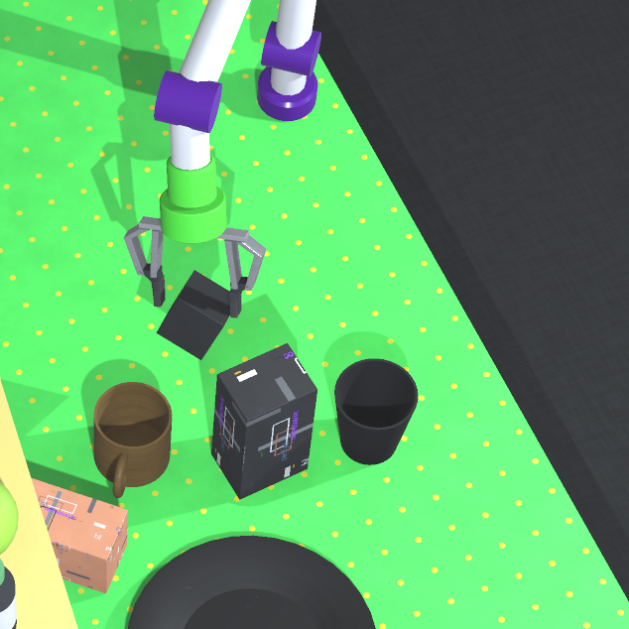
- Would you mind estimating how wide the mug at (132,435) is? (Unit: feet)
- 0.3 feet
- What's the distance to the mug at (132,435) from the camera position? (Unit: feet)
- 11.2 feet
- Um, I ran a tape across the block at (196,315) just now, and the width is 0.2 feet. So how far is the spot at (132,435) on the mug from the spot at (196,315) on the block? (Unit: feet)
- 0.7 feet
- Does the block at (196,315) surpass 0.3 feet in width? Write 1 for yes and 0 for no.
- 0
